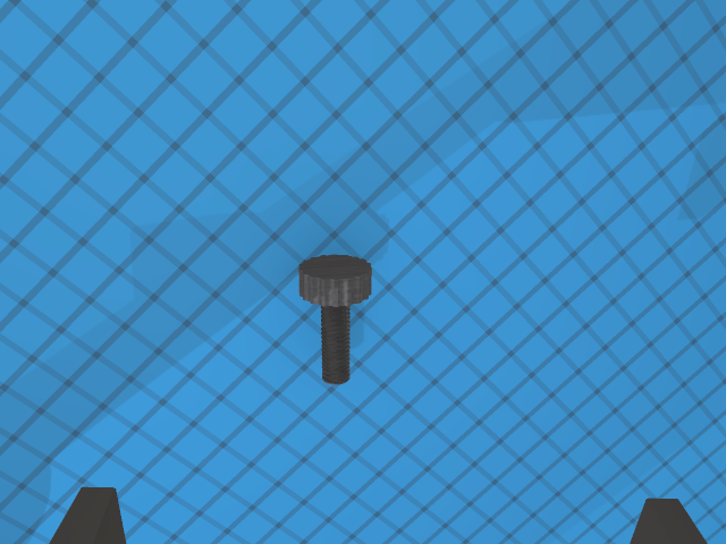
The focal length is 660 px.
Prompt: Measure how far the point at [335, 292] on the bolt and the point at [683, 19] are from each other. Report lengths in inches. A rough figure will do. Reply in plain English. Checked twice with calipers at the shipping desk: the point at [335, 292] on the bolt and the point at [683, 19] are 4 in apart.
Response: It comes to 4 in.

